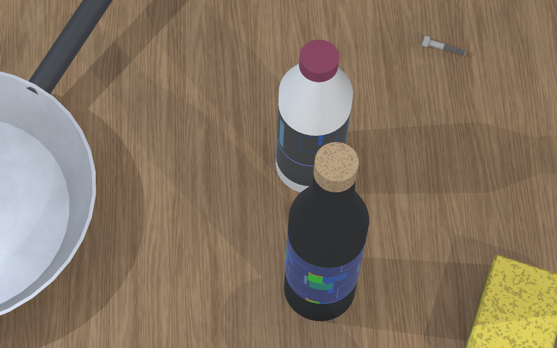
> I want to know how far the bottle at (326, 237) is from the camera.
approximately 93.8 cm
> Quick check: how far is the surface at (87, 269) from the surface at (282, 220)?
approximately 17 cm
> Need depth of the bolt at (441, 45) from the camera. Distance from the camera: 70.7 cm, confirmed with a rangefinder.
70.7 cm
